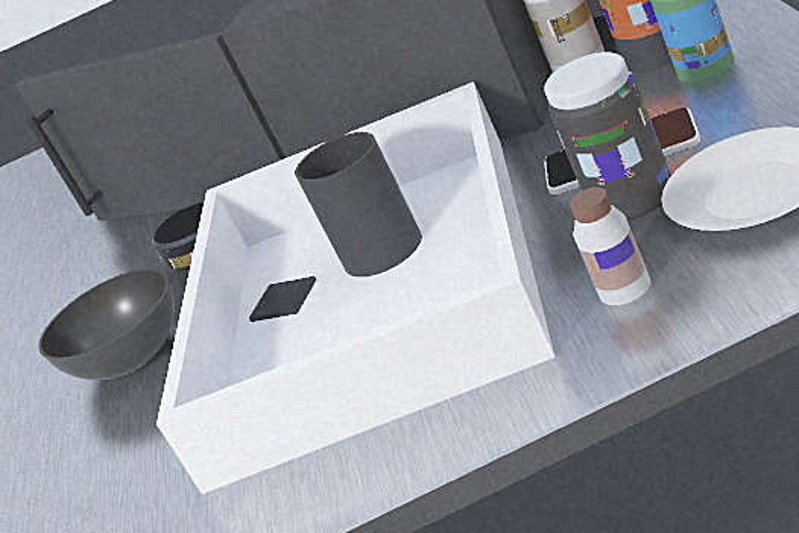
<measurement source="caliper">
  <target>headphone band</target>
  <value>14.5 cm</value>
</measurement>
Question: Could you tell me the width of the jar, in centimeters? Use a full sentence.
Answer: Edge to edge, the jar spans 7.6 cm.

